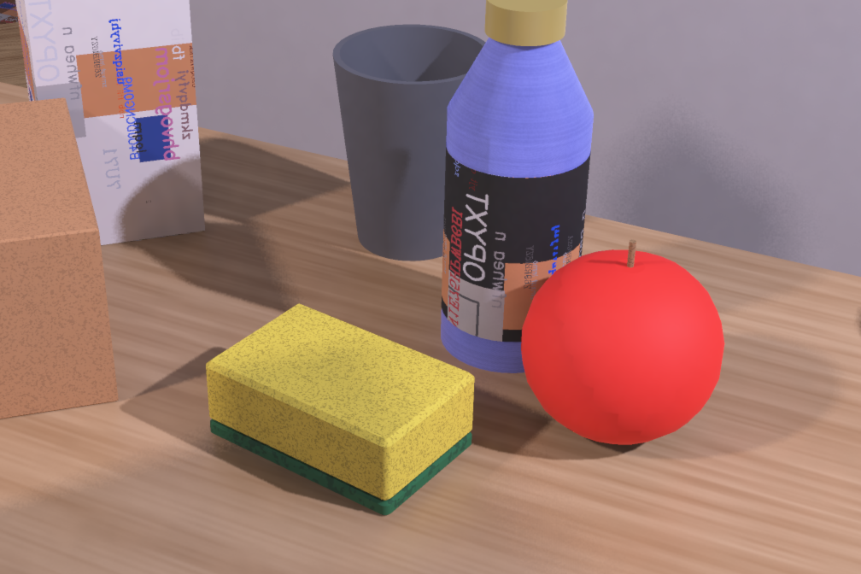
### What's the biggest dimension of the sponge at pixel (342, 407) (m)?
0.097

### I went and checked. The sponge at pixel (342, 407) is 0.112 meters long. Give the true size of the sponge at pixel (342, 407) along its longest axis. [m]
0.112

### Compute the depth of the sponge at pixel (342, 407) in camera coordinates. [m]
0.595

